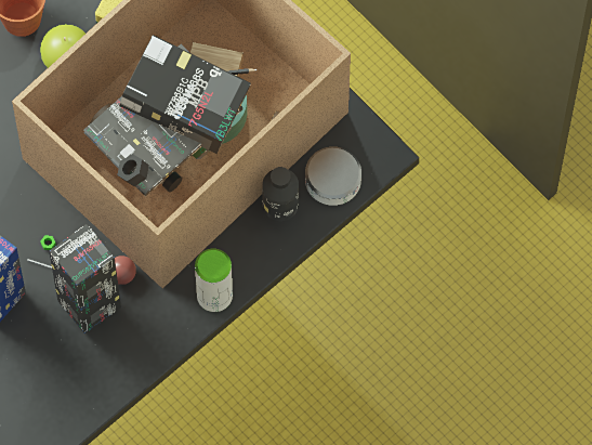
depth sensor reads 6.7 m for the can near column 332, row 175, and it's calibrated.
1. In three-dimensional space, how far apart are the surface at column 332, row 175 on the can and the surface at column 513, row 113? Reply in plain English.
I get 0.95 m.
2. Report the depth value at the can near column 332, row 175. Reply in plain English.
From what you told me, 6.7 m.
